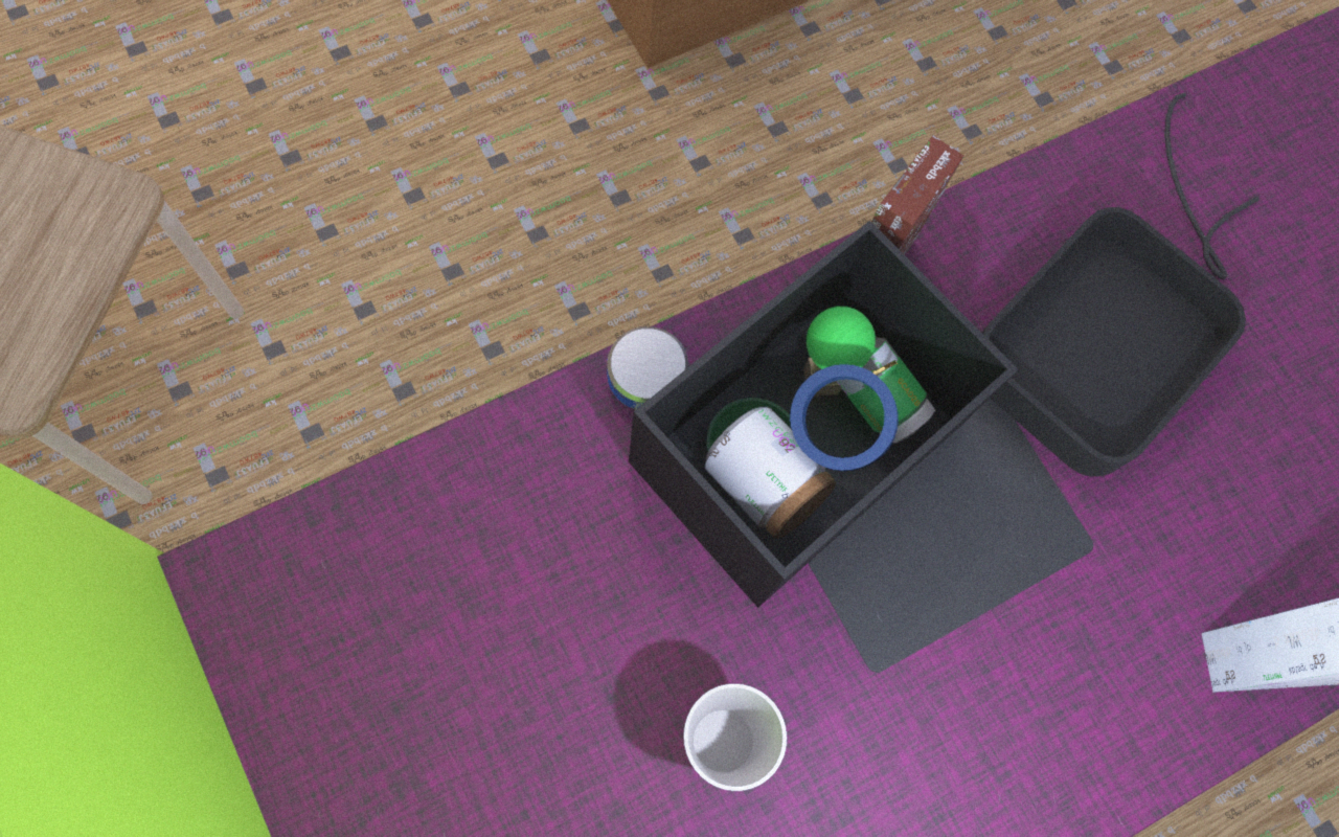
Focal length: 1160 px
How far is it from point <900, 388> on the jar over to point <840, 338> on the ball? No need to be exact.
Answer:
10 cm.
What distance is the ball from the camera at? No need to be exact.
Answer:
111 cm.
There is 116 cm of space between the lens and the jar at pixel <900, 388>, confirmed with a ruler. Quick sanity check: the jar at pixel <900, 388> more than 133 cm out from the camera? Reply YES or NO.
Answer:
NO.
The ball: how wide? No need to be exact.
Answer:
6 cm.
